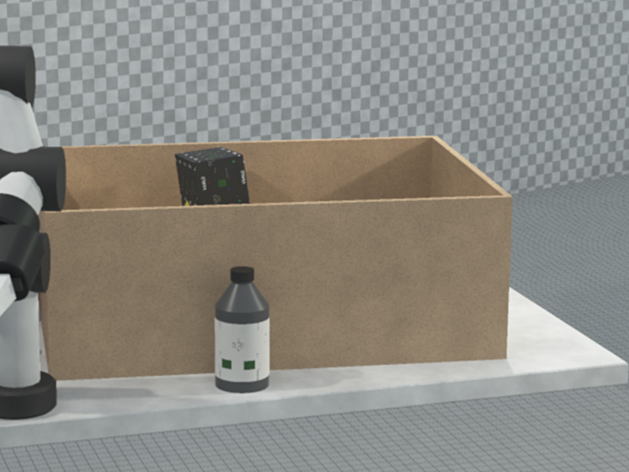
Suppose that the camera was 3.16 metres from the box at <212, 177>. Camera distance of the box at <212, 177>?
Using the given value, 3.16 metres.
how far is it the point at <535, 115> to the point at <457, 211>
5.68 metres
